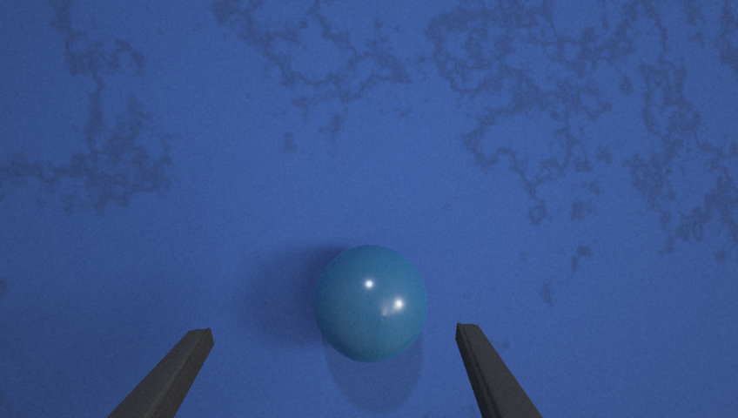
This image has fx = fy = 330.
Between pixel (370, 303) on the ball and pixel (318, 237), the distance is 64 mm.
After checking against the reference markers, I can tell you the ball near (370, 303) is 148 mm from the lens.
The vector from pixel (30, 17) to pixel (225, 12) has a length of 97 mm.
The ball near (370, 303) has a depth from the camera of 148 mm.
